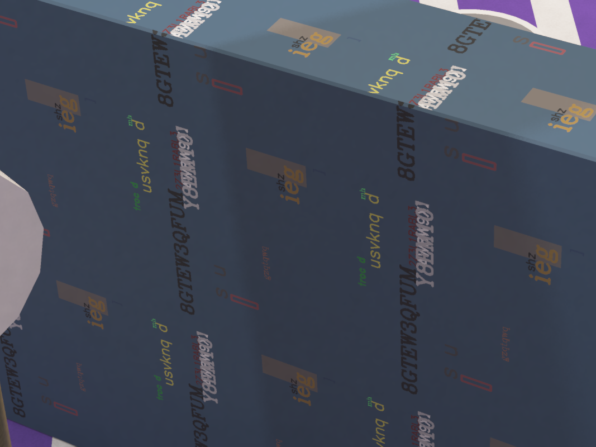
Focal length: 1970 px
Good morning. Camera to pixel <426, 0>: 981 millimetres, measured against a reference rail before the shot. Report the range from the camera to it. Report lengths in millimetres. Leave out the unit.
981

